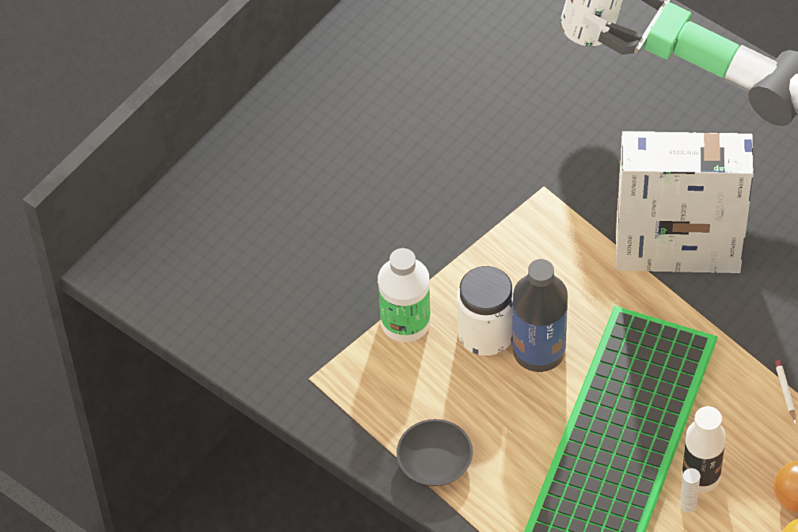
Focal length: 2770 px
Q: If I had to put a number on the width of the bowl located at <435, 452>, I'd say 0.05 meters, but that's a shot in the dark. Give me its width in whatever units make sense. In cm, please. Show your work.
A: Distance from the camera ≈ 322.1 cm
Edge pixels: (397, 452), (472, 452)
Size in the image = 472 − 397 = 75 px
Real size = distance from the camera × size in the image / focal length = 322.1 × 75 / 2770 = 8.7 cm
